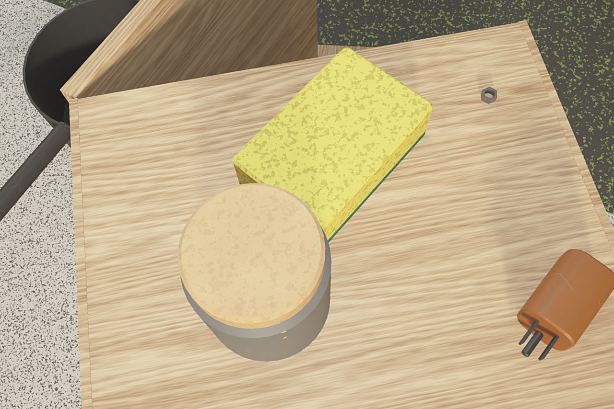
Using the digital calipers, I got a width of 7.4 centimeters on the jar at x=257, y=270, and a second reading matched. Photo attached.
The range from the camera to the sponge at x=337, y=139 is 38.5 centimeters.
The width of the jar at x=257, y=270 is 7.4 centimeters.
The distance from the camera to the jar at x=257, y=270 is 28.6 centimeters.
